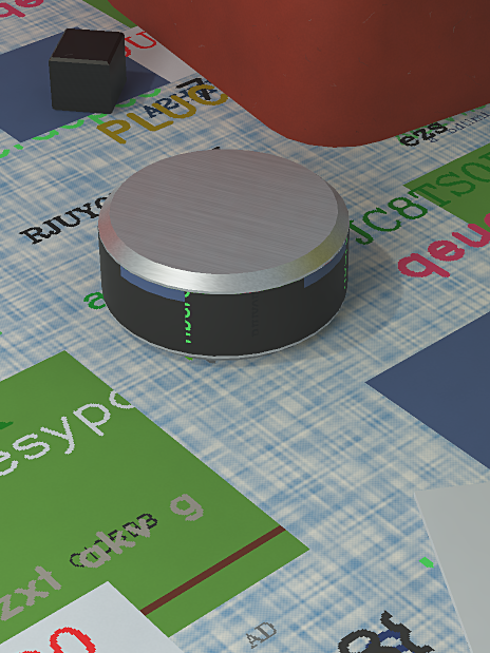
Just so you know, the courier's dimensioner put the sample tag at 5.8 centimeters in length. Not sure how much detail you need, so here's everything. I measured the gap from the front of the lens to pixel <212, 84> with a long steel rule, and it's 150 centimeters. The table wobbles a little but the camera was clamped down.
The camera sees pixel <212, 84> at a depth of 150 centimeters.
